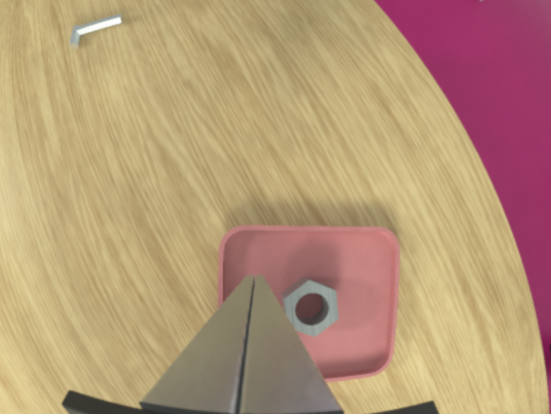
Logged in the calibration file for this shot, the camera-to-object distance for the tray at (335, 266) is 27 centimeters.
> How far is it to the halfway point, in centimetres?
13.5 centimeters
